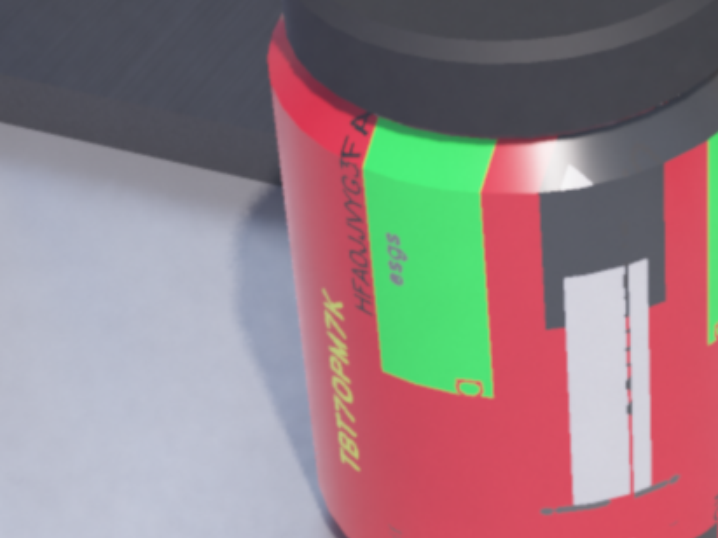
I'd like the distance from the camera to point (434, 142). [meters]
0.36 m
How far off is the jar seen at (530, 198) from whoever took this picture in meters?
0.357 m
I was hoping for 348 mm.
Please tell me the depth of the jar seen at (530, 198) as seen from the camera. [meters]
0.357 m
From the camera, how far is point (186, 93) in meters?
0.502 m
